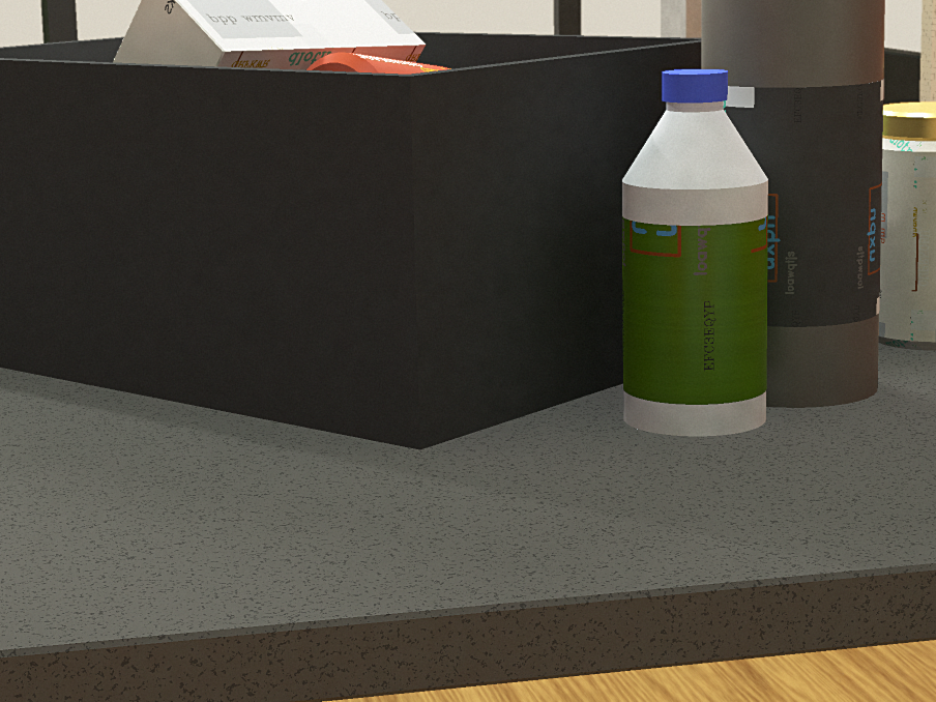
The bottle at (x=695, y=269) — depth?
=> around 925 millimeters
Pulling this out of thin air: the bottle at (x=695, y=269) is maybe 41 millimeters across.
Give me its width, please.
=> around 66 millimeters
